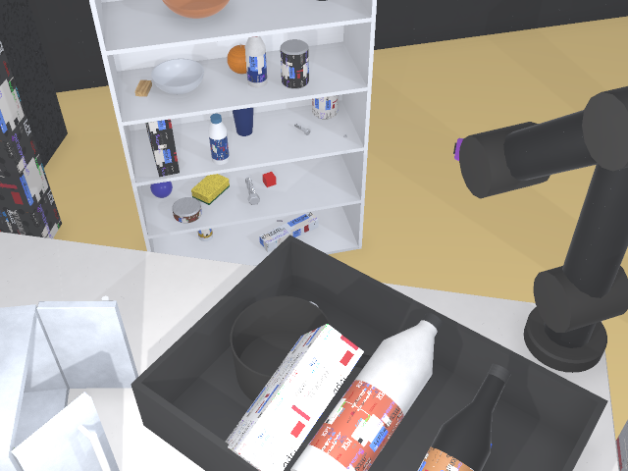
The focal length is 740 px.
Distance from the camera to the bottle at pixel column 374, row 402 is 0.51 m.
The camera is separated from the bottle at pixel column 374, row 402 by 0.51 m.
